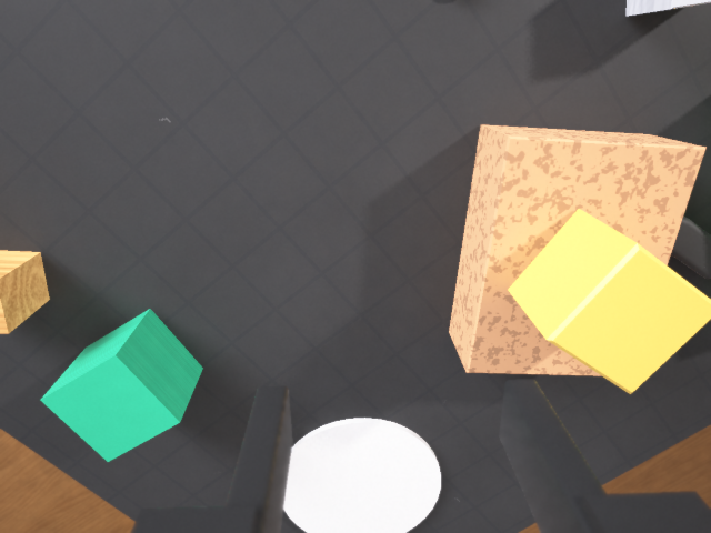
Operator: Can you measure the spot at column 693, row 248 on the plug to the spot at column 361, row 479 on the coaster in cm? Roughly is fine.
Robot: about 21 centimeters
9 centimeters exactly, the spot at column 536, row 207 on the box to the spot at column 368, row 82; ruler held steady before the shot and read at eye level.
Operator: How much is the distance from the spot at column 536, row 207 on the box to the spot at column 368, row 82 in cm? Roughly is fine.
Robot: 9 centimeters
